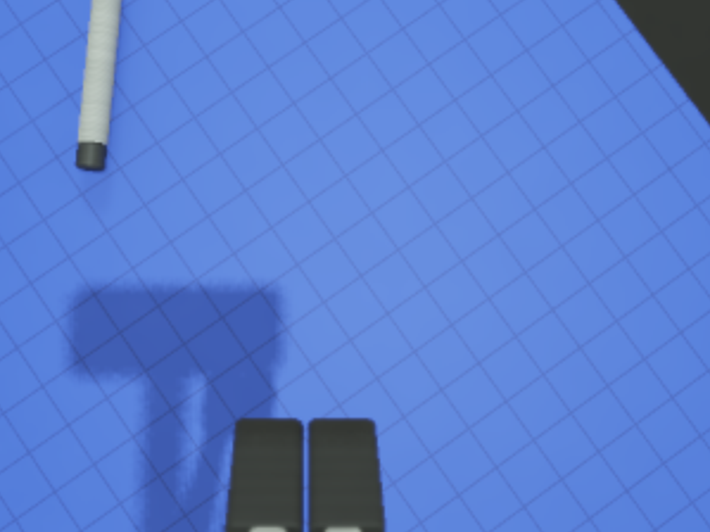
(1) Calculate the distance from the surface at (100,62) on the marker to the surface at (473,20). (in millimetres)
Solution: About 144 mm.
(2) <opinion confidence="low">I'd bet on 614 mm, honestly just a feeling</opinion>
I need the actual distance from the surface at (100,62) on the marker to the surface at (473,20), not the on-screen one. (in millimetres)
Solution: About 144 mm.
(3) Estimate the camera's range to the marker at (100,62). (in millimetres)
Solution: About 279 mm.
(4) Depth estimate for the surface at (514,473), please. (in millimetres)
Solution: About 296 mm.
